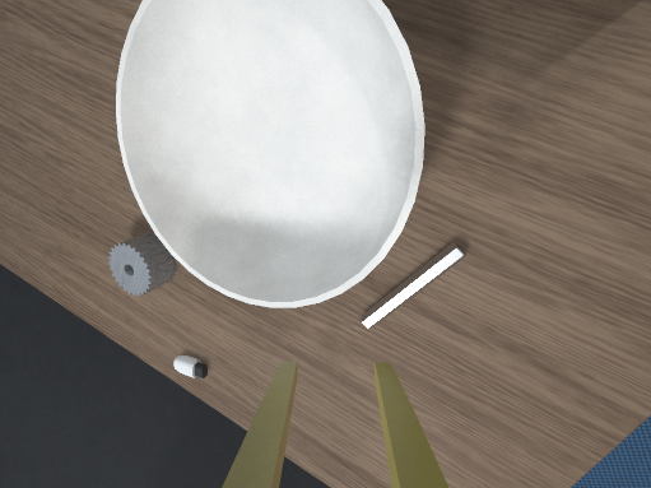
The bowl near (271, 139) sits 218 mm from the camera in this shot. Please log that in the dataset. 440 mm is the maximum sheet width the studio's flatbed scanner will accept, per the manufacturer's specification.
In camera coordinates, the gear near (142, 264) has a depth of 267 mm.
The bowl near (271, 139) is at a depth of 218 mm.
